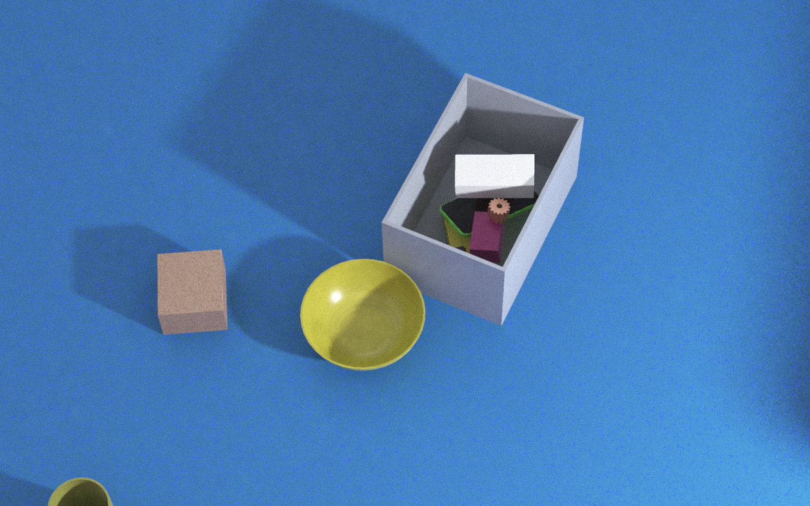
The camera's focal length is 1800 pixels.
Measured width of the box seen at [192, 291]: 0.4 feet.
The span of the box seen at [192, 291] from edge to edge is 0.4 feet.
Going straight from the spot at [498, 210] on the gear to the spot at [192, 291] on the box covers 1.8 feet.
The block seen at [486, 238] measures 0.2 feet across.
